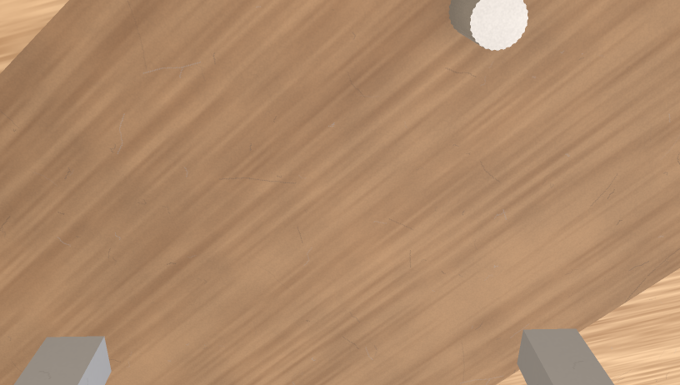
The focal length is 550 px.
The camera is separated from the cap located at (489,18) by 17 cm.
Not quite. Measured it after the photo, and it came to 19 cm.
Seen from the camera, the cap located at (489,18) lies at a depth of 19 cm.
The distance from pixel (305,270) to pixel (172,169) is 8 cm.
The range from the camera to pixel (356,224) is 26 cm.
